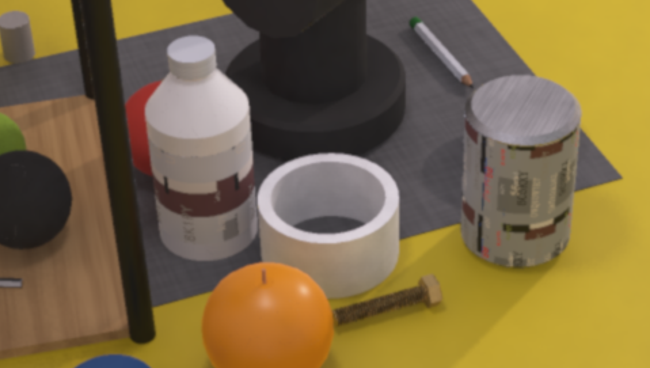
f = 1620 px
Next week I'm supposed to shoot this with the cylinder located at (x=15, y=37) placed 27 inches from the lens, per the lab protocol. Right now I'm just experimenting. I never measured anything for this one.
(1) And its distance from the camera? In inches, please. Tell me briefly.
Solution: Depth: 49.8 inches.
